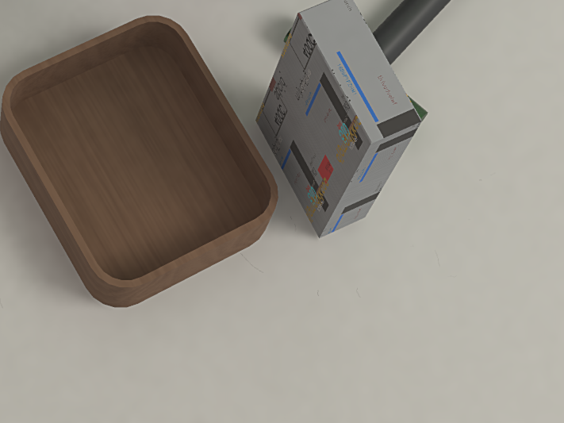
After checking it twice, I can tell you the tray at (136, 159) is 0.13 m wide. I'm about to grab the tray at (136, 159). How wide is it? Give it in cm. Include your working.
Real size ≈ 13.0 cm (from the question)
There's nothing to calculate: the width is 13.0 cm.
